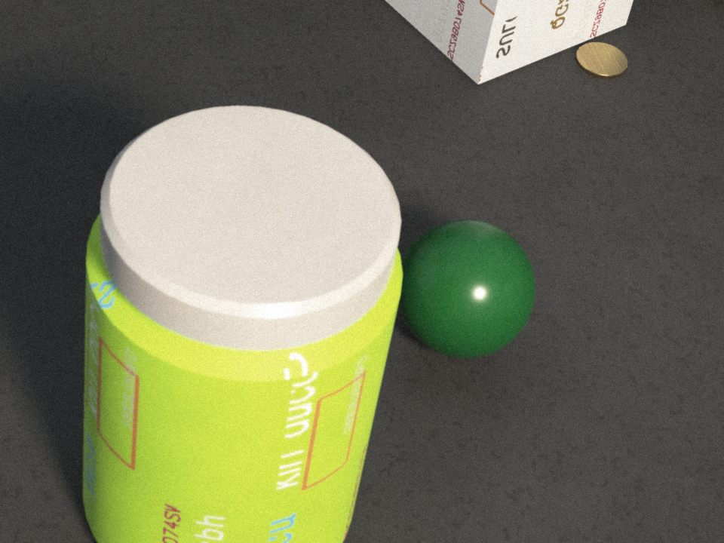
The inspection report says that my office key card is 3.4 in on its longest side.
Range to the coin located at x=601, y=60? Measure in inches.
Measured from the camera, the coin located at x=601, y=60 is 24.6 in away.
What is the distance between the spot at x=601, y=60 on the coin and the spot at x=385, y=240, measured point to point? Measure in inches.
In the real scene, the spot at x=601, y=60 on the coin and the spot at x=385, y=240 are separated by 10.8 in, point to point.
